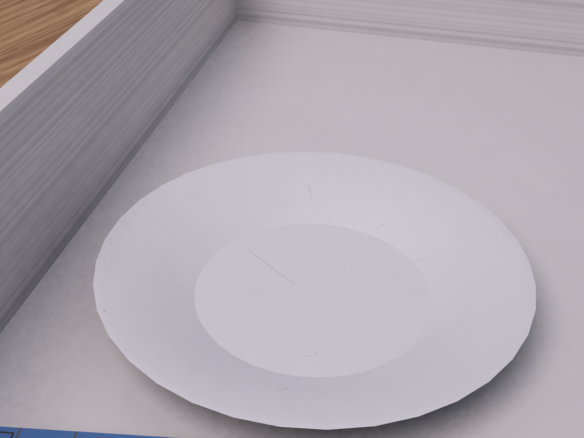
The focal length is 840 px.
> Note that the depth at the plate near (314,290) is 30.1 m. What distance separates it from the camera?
Roughly 30.1 centimeters. The 30.1 m figure must have the wrong number or unit.
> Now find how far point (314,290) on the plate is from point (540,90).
21.6 centimeters
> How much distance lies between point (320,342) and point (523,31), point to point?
28.5 centimeters
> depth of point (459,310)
28.6 centimeters
